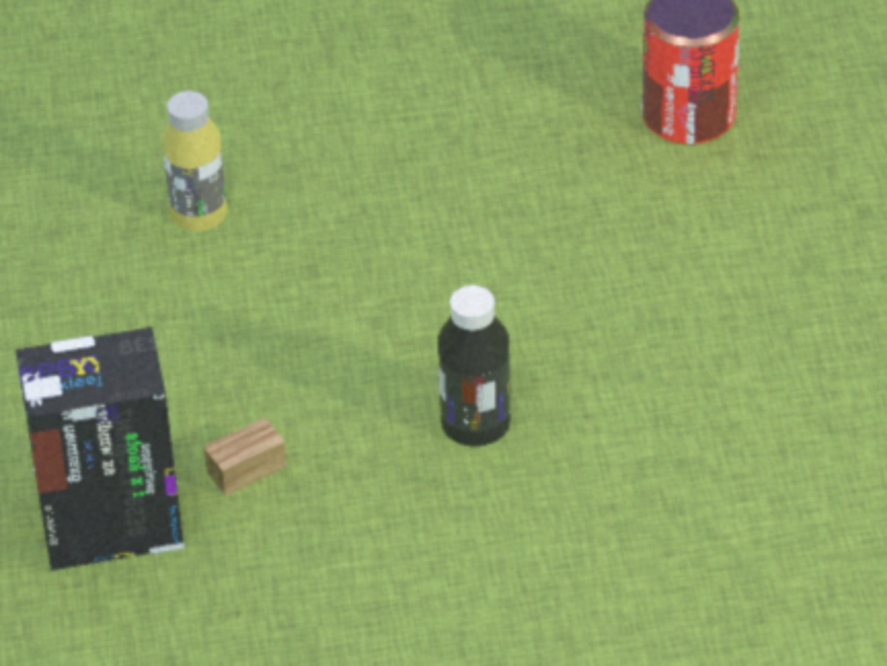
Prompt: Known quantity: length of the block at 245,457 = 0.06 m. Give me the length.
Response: I'll go with the given 0.06 m.

